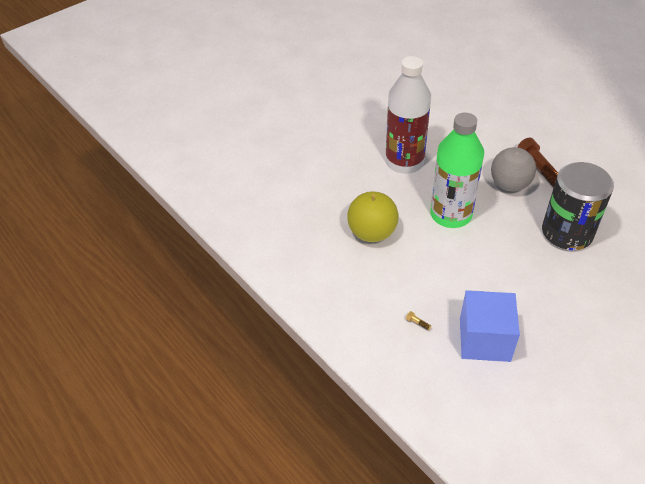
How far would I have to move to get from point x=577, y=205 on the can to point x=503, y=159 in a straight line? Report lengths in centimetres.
15.1 centimetres

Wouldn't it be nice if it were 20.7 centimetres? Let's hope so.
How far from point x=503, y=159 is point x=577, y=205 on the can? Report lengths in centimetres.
15.1 centimetres

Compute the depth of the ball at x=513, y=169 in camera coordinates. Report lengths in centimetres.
101.9 centimetres

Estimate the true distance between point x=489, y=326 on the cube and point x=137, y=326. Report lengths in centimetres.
108.8 centimetres

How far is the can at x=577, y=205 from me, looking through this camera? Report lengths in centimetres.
91.7 centimetres

